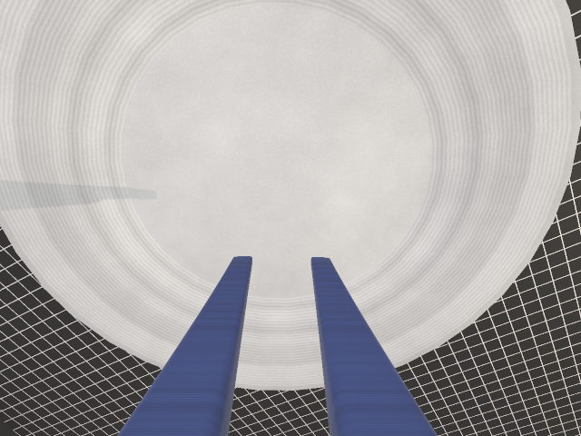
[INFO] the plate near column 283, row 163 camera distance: 173 mm
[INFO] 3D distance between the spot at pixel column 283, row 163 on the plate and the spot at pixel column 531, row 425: 254 mm
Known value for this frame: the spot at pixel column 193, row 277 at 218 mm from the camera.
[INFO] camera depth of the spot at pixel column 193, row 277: 218 mm
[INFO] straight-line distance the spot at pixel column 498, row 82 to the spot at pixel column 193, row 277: 177 mm
